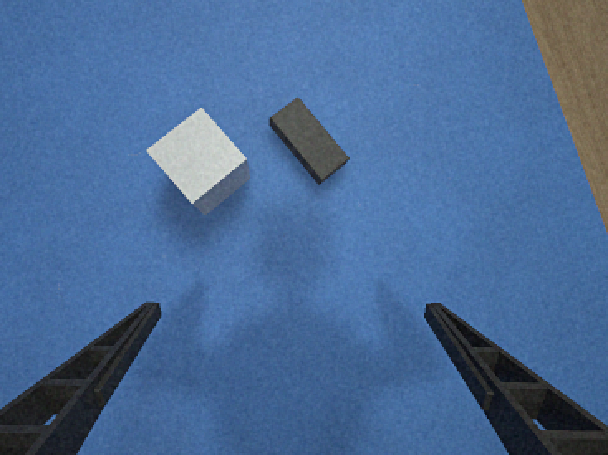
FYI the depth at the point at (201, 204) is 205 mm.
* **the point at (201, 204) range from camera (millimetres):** 205
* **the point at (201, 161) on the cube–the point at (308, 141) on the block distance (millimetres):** 79
